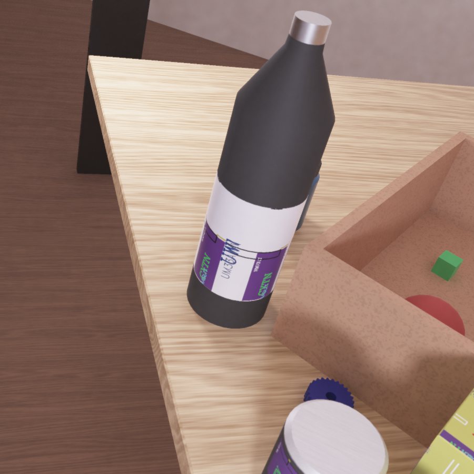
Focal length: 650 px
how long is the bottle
around 315 millimeters
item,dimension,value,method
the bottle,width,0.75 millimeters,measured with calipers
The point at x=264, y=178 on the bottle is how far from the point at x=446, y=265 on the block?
~352 millimeters
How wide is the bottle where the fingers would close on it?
Roughly 85 millimeters. The 0.75 millimeters figure must have the wrong number or unit.
